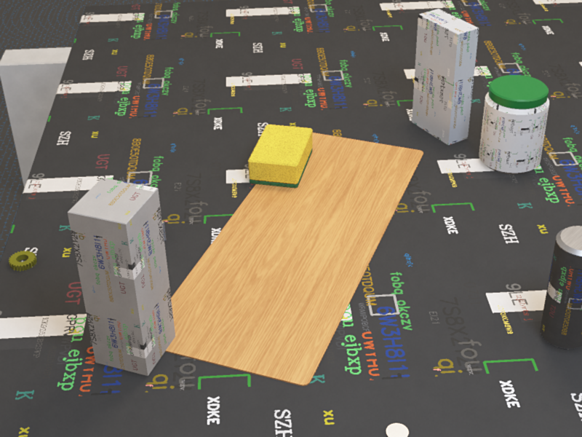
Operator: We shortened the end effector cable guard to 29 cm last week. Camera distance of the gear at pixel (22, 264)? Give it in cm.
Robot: 115.1 cm
